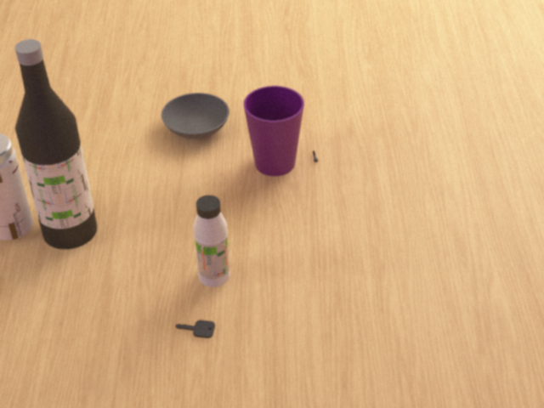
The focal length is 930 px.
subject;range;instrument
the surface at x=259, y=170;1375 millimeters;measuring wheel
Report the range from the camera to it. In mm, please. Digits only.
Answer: 1375
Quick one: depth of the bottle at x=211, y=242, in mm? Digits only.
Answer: 1156
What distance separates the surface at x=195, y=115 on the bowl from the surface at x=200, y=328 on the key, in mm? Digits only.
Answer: 438
